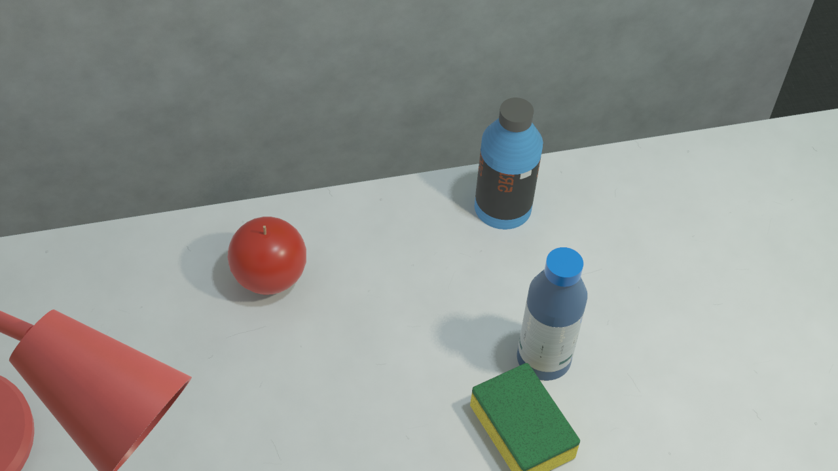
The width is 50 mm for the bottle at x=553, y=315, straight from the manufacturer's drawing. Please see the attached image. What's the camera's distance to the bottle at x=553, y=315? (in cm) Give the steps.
Real span = 5.0 cm (as stated)
Opposite edges: (525, 307), (581, 320)
Span in pixels = √((581 − 525)² + (320 − 307)²) = 57 px
Focal length ≈ 1270 px
Distance from the camera = focal length × real span / span in pixels = 1270 × 5.0 / 57 = 111.4 cm
